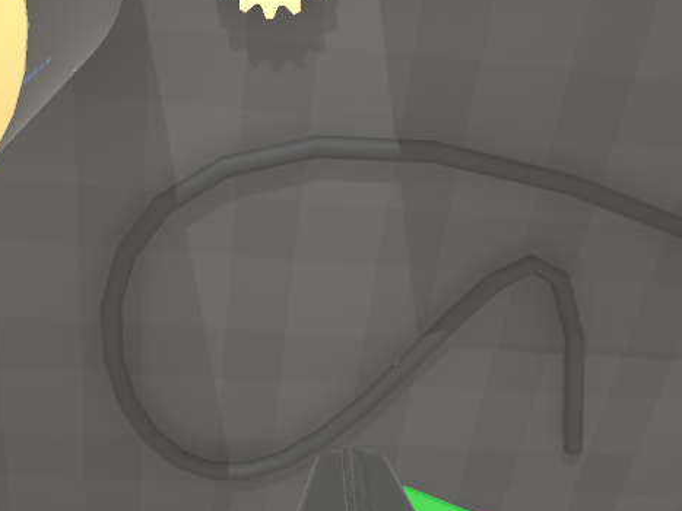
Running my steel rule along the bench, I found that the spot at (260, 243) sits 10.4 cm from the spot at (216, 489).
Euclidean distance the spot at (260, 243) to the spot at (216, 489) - 10.4 cm
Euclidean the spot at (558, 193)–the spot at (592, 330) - 5.6 cm
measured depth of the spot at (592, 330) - 26.2 cm
